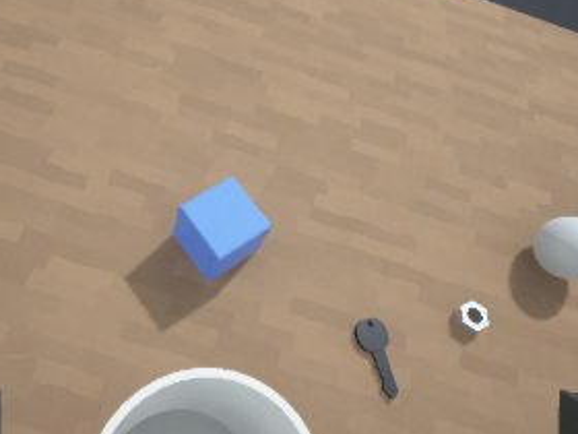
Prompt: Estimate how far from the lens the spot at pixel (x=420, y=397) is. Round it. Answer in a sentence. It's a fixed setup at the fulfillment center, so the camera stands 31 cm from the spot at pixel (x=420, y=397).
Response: The z-distance from the camera to the spot at pixel (x=420, y=397) is 31 cm.

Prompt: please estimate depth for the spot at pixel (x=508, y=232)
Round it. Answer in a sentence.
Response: The range from the camera to the spot at pixel (x=508, y=232) is 38 cm.

